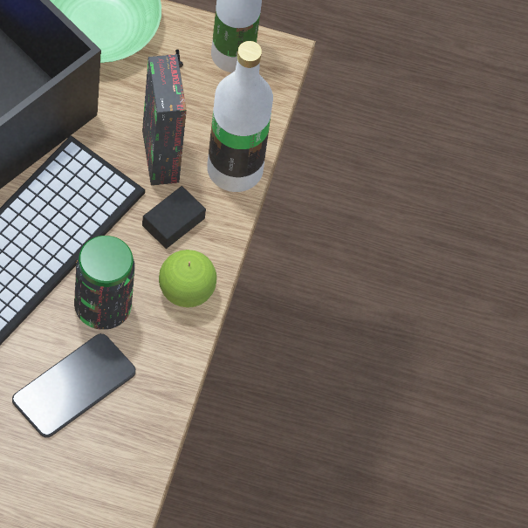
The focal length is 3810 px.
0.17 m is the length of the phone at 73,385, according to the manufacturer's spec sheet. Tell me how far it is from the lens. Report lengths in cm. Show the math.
Actual size = 17.0 cm (given)
Opposite edges: (26, 419), (120, 351)
Size in pixels = sqrt((120 - 26)^2 + (419 - 351)^2) = 116 px
Distance = focal length * actual size / size in pixels = 3810 * 17.0 / 116 = 558.4 cm
